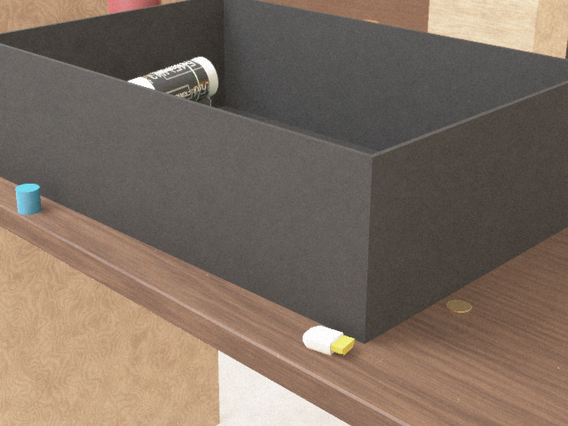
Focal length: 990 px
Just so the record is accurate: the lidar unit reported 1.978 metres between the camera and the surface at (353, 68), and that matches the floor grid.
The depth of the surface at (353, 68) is 1.978 metres.
